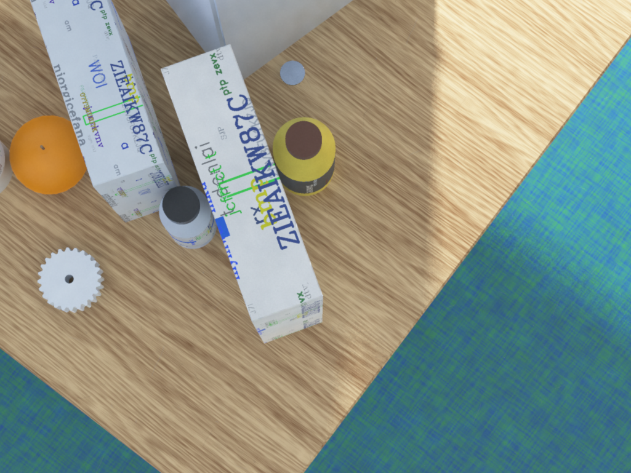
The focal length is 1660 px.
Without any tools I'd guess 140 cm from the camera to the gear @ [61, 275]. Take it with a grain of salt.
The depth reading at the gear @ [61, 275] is 145 cm.
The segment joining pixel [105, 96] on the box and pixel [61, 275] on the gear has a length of 23 cm.
